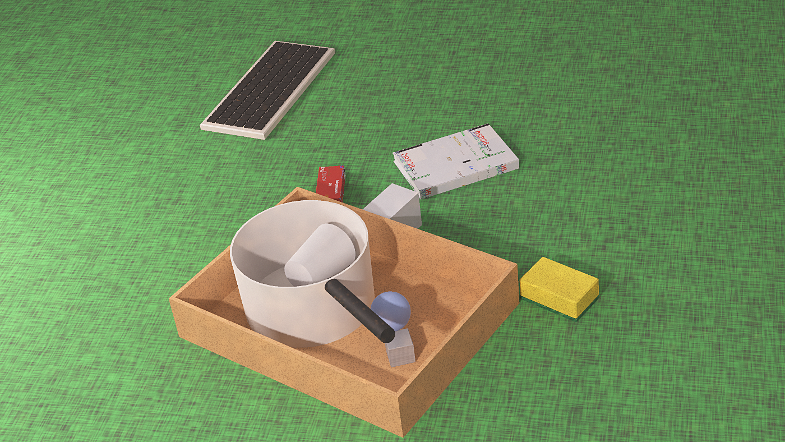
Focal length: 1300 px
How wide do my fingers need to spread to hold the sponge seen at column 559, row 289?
0.07 meters
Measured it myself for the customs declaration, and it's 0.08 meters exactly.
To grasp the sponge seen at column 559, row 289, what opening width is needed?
0.08 meters
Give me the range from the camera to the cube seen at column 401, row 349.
2.05 meters
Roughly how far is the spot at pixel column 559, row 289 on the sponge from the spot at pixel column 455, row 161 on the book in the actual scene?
0.44 meters
